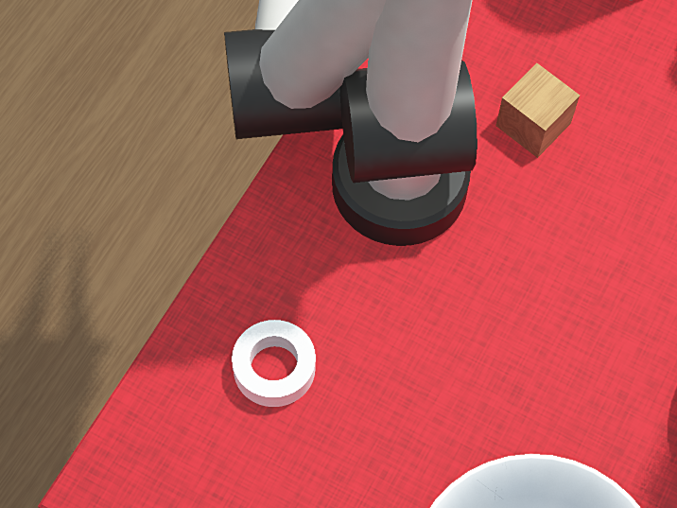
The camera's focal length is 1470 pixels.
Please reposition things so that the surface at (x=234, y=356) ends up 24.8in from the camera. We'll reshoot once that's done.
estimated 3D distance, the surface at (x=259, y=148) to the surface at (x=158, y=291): 9.1in.
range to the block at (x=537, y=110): 41in.
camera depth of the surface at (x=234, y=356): 38.6in.
